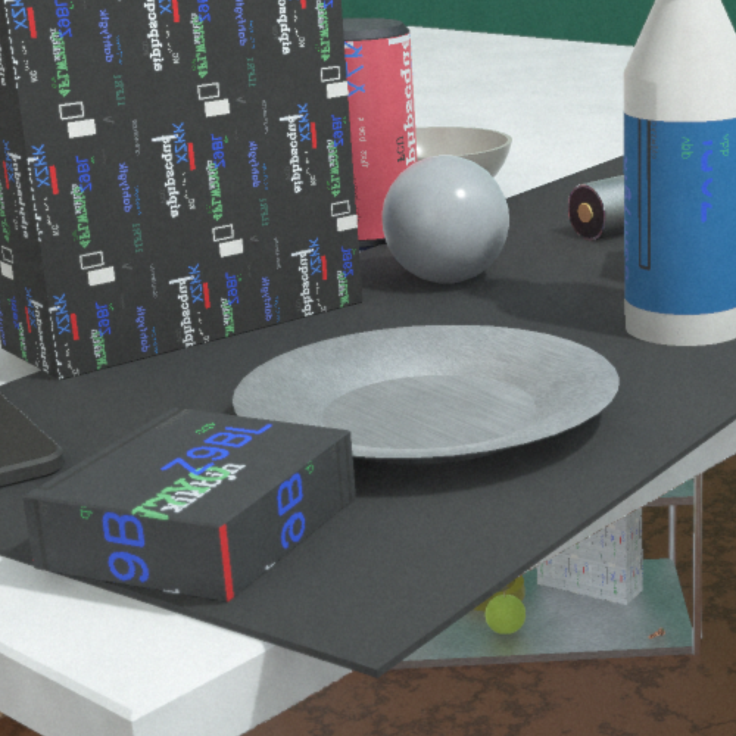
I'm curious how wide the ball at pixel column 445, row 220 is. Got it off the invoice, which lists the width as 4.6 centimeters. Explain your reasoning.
Real size = 4.6 cm (from the question)
Answer: 4.6 cm
